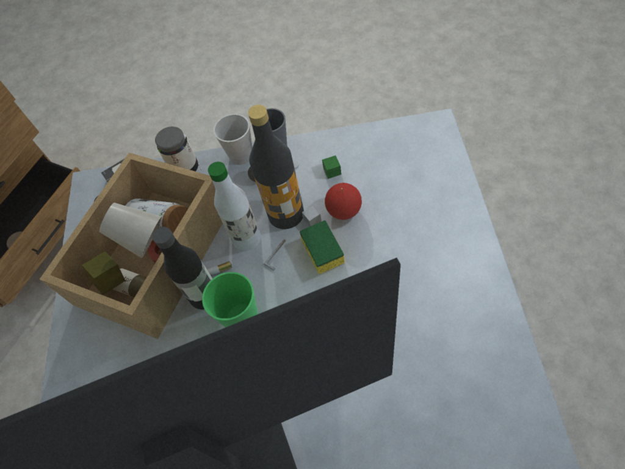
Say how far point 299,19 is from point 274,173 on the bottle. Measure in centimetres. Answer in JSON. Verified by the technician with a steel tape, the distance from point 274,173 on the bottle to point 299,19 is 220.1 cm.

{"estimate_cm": 220.1}

